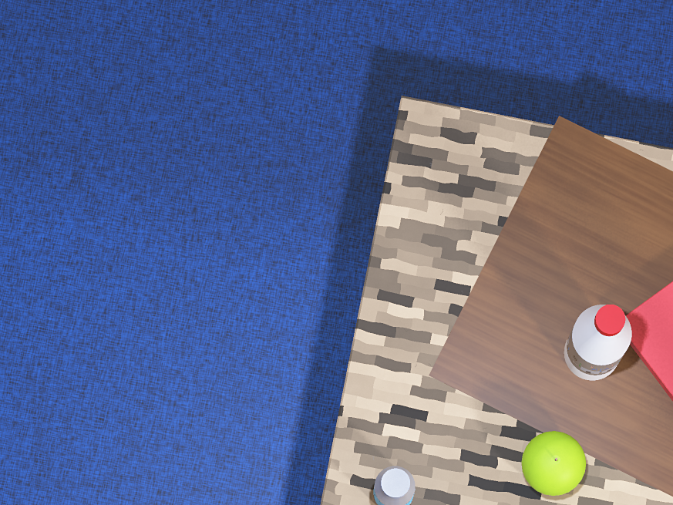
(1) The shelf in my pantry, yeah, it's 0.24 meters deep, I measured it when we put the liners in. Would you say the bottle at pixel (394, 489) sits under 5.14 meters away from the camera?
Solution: Yes.
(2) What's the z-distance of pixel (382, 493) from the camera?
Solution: It's 3.49 meters away.
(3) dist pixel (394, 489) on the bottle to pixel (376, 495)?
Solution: Estimated: 0.04 meters.
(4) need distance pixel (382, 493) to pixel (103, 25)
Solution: Just about 1.06 meters.
